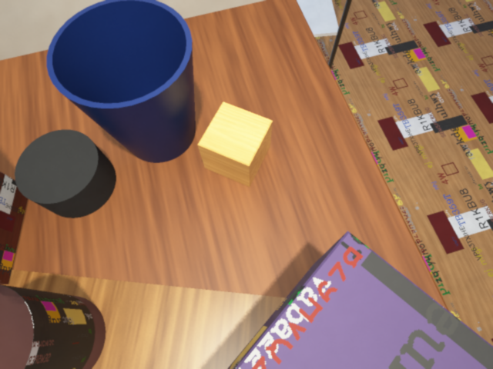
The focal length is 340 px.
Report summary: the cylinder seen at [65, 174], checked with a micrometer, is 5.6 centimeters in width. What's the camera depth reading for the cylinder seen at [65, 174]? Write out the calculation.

Physical span ~ 5.6 cm (as stated)
Edge pixels: (32, 142), (98, 208)
Span in the image = sqrt((98 - 32)**2 + (208 - 142)**2) = 93 px
Depth = focal length * physical span / span in the image = 340 * 5.6 / 93 = 20.5 cm
